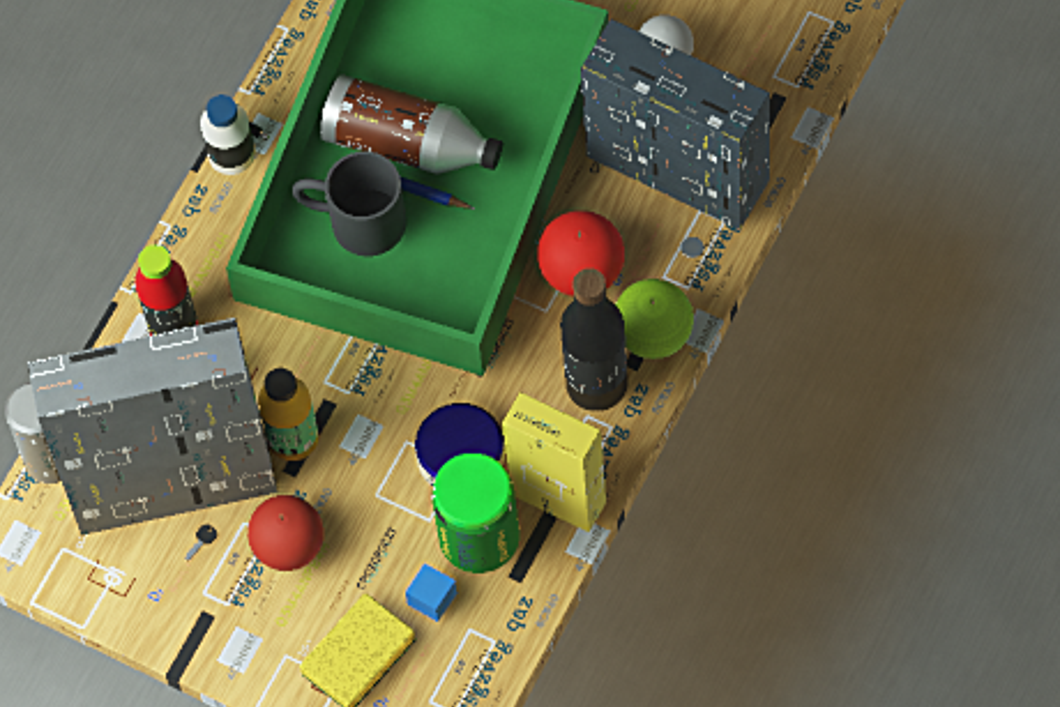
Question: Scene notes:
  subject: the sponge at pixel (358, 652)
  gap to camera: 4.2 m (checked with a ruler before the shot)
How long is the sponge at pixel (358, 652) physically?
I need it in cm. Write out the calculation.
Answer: Distance from the camera = 420.0 cm (from the question)
Endpoints: (323, 691), (392, 613)
Apparent span = √((392 - 323)² + (691 - 613)²) = 104 px
Focal length ≈ 4460 px
Actual span = distance from the camera × apparent span / focal length = 420.0 × 104 / 4460 = 9.8 cm
